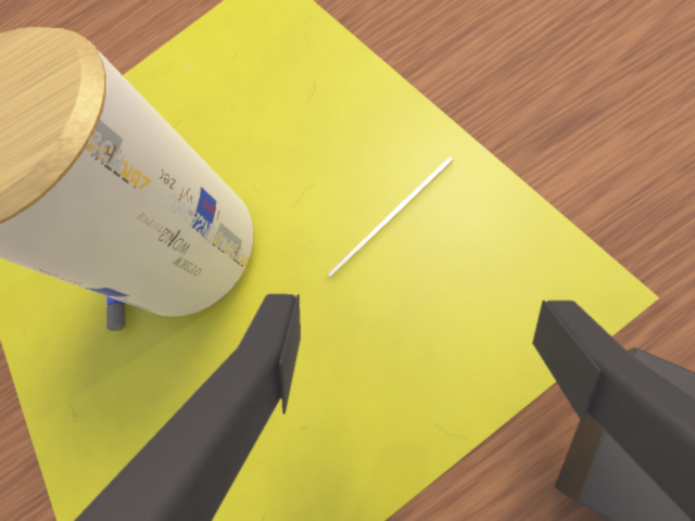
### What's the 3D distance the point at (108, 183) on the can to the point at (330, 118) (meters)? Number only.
0.136

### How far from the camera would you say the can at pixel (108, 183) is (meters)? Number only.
0.128

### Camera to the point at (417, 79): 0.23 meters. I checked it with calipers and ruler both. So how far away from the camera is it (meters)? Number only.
0.23

